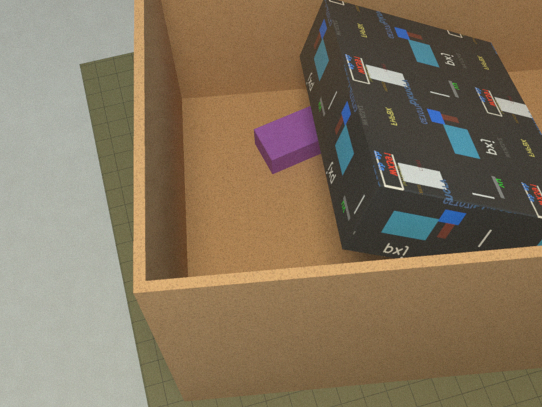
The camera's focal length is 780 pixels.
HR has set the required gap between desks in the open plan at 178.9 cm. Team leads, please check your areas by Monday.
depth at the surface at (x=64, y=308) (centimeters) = 150.5
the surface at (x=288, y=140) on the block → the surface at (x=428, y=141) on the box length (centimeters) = 19.9
